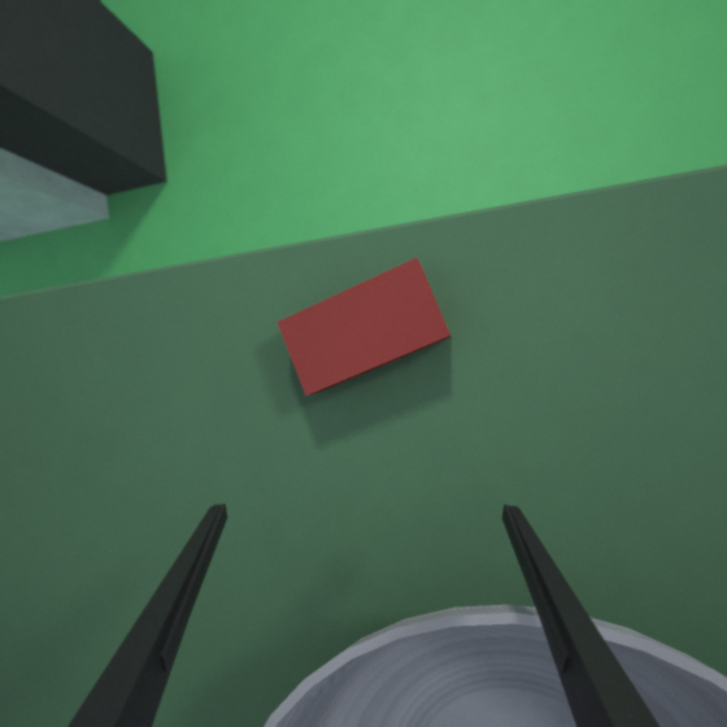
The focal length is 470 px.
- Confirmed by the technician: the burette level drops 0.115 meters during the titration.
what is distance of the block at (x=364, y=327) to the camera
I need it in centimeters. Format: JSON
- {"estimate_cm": 17.5}
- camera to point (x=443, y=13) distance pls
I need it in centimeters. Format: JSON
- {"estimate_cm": 108.9}
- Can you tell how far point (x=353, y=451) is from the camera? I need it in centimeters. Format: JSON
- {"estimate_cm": 19.3}
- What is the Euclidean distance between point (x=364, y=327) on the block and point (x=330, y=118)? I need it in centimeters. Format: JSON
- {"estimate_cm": 114.3}
